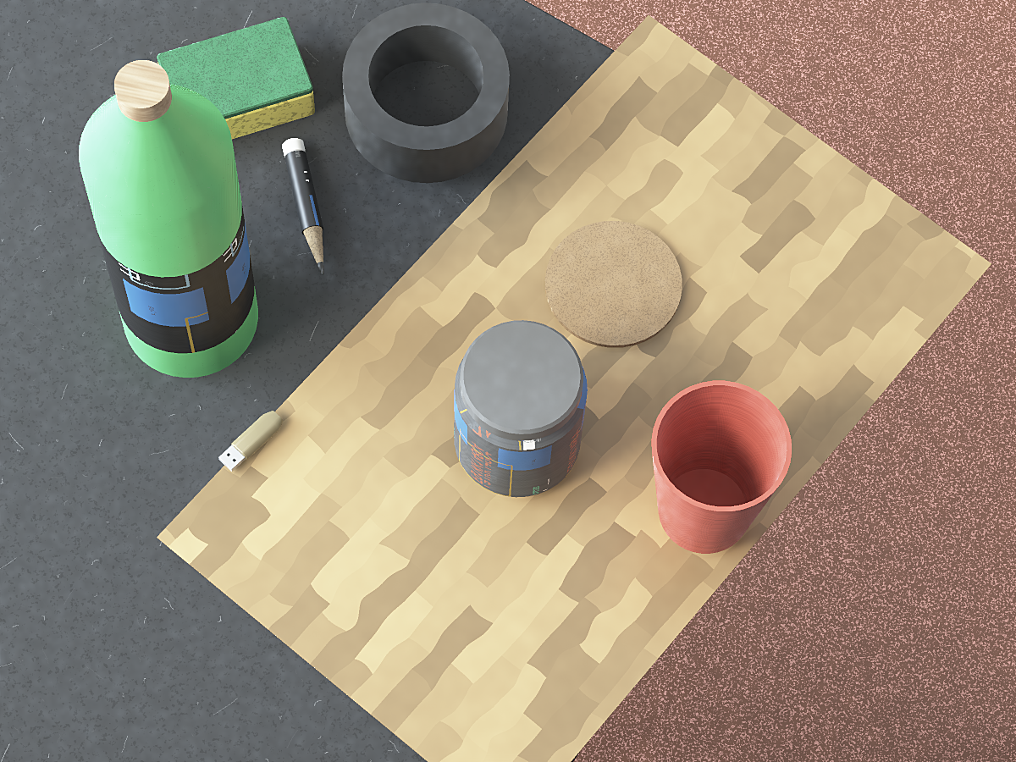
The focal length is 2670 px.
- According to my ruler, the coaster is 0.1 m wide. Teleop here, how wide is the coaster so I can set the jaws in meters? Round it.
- 0.1 m.
